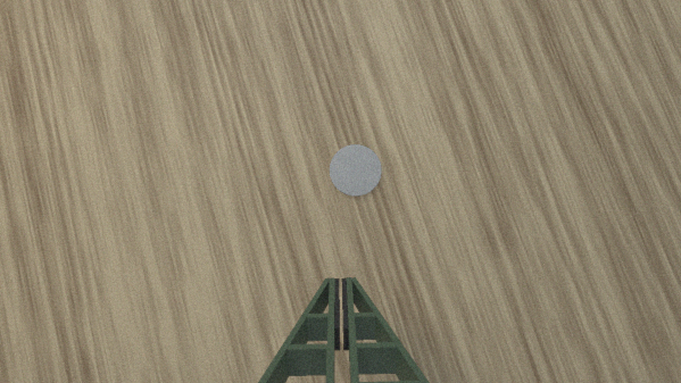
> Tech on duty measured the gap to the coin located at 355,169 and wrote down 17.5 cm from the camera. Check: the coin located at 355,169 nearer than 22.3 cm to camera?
Yes
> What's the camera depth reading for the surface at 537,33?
18.5 cm
